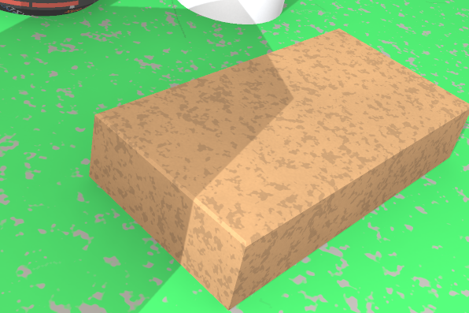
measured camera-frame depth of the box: 19.5 cm.
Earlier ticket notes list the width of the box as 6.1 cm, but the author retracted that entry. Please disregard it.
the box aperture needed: 6.6 cm.
